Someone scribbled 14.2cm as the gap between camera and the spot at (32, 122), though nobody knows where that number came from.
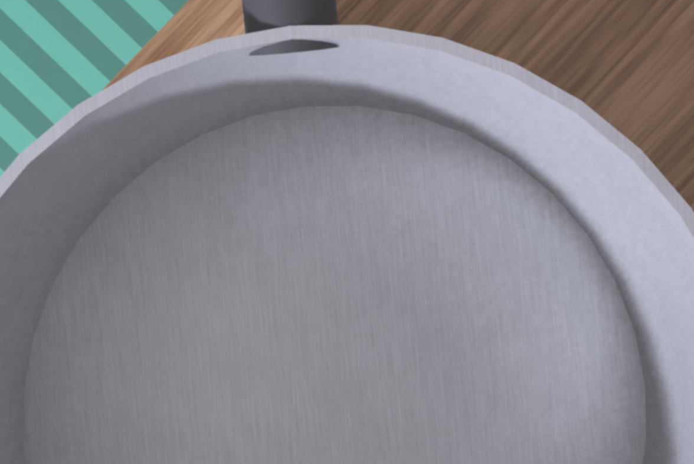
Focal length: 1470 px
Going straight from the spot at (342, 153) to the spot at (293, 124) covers 1.7cm.
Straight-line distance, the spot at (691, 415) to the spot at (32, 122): 108.7cm.
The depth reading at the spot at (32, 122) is 139.4cm.
